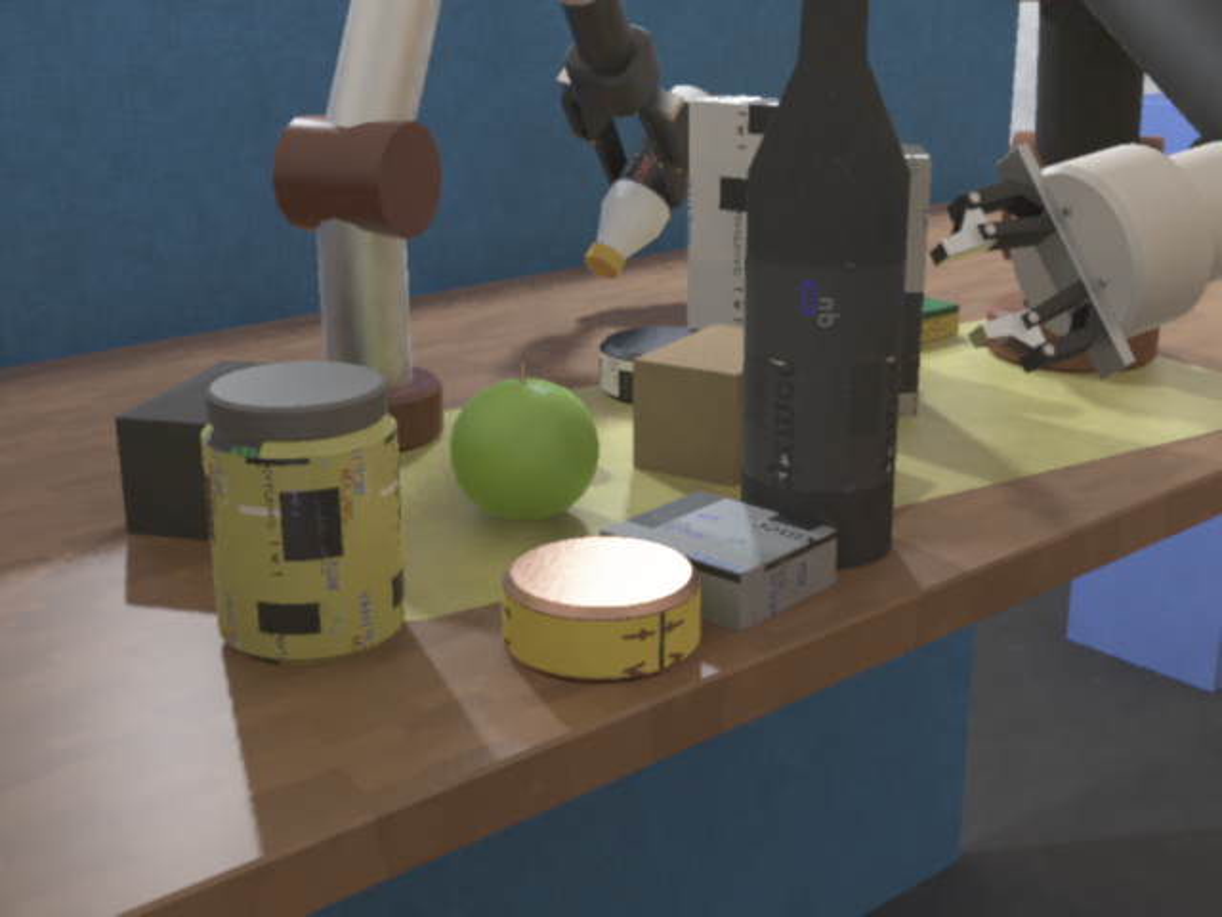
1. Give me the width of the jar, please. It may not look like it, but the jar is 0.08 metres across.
0.08 metres
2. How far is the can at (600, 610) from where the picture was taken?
Approx. 0.657 metres
